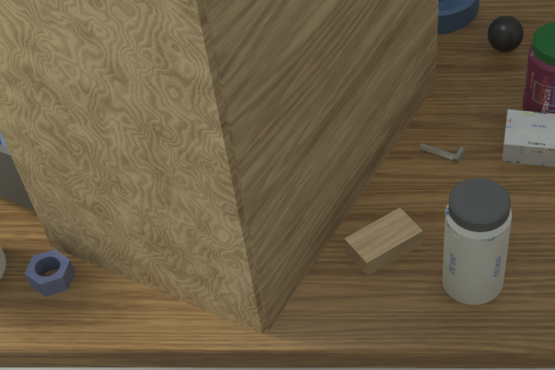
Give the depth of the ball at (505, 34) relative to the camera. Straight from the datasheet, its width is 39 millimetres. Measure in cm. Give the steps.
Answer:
True size = 3.9 cm (given)
Opposite edges: (487, 34), (523, 34)
Size in pixels = 523 - 487 = 36 px
Focal length ≈ 990 px
Depth = focal length · true size / size in pixels = 990 · 3.9 / 36 = 107.2 cm
